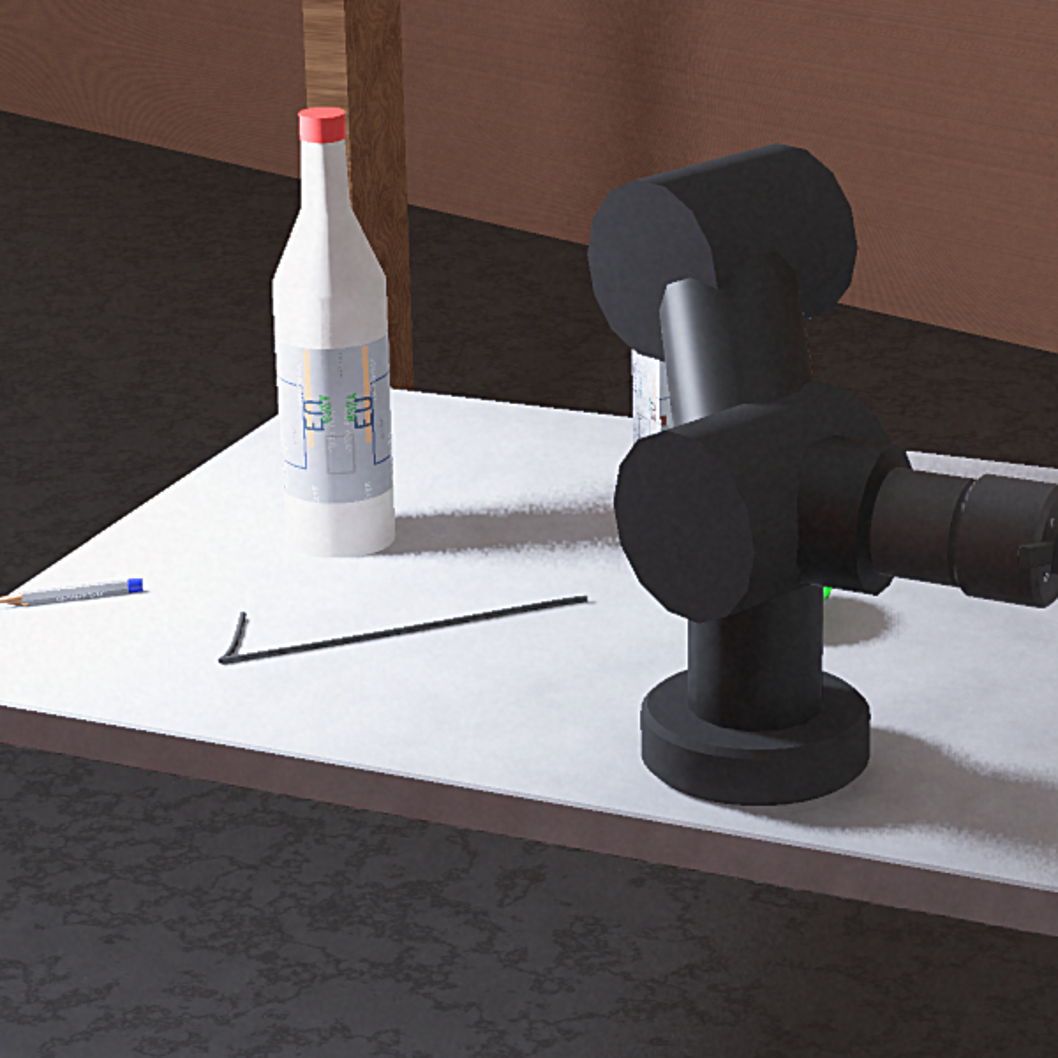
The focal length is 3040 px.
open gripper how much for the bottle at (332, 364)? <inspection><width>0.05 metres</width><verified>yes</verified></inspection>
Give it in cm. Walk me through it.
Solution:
Actual size ≈ 5.0 cm, as given
Answer: 5.0 cm
